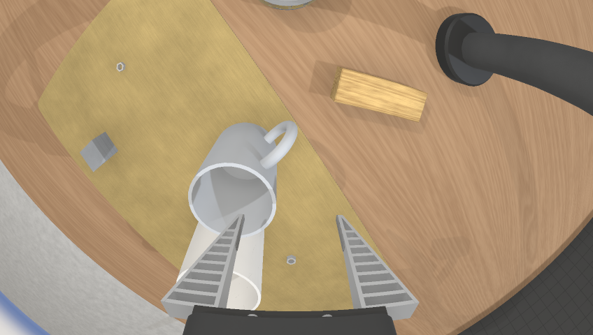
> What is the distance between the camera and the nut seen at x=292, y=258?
36.6 centimeters
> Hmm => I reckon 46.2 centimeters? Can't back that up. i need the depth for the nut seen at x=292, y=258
36.6 centimeters
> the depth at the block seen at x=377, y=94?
25.3 centimeters
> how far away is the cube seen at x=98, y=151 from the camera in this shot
25.1 centimeters
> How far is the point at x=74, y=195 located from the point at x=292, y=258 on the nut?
36 centimeters
